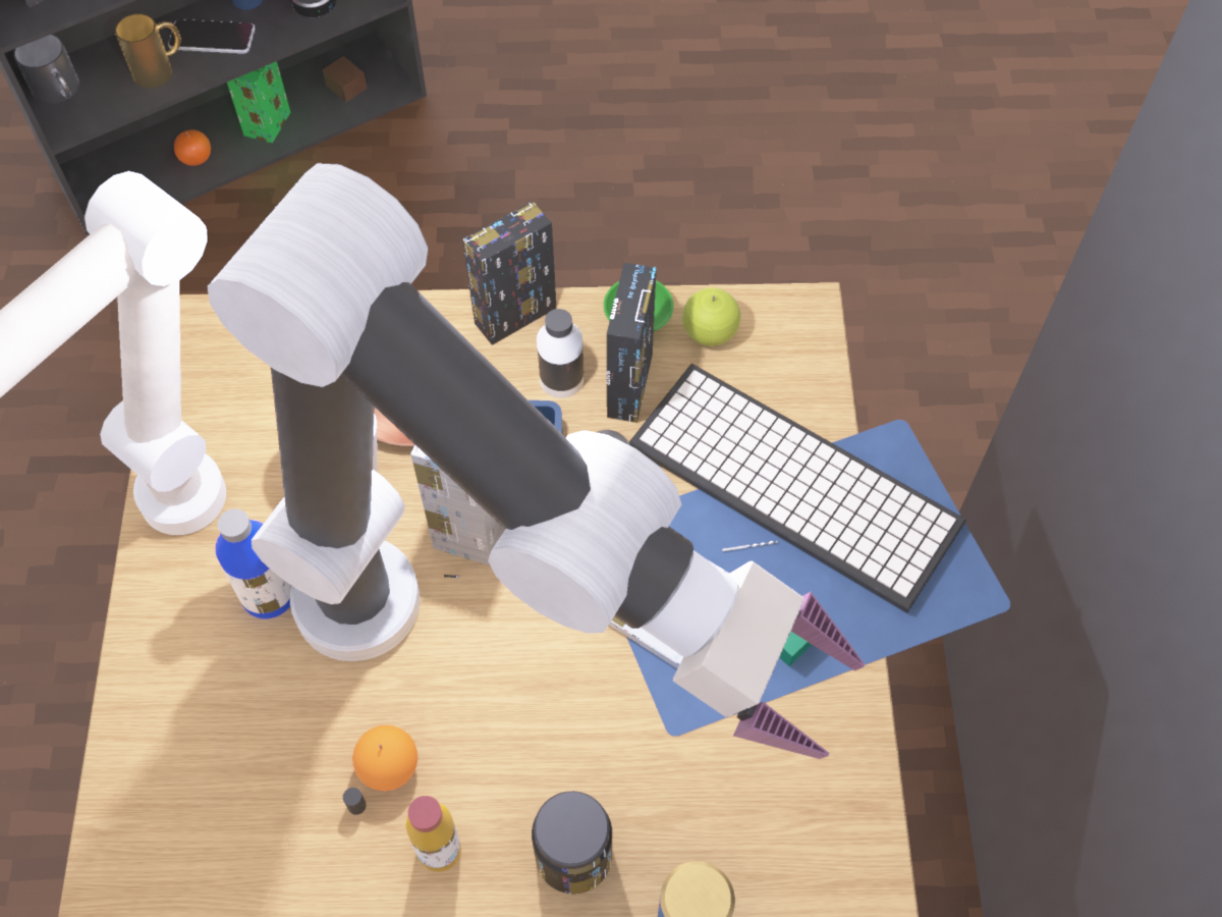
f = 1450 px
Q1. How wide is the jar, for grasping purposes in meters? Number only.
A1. 0.07

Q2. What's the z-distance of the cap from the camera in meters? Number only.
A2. 1.41

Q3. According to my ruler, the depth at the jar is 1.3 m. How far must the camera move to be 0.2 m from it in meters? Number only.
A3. 1.1

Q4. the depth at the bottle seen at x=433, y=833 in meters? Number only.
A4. 1.3

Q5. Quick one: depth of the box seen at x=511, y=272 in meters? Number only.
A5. 1.6

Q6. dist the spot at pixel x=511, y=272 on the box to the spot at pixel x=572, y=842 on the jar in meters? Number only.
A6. 0.63

